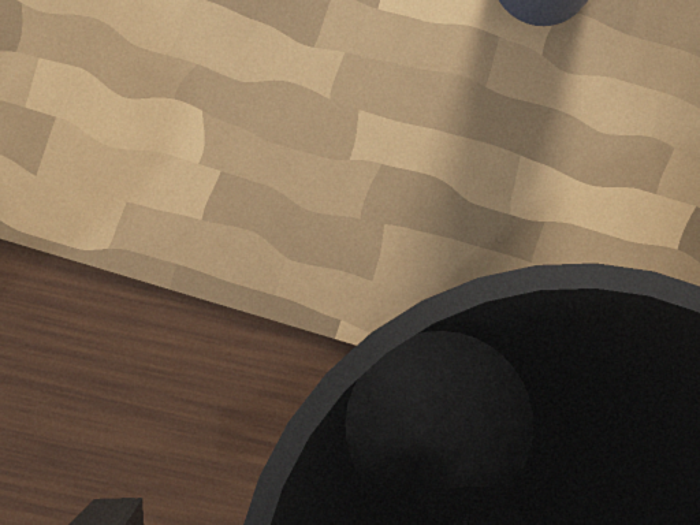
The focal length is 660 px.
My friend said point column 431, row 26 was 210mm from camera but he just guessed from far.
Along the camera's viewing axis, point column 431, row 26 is 186mm out.
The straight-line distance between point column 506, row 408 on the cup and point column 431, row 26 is 109mm.
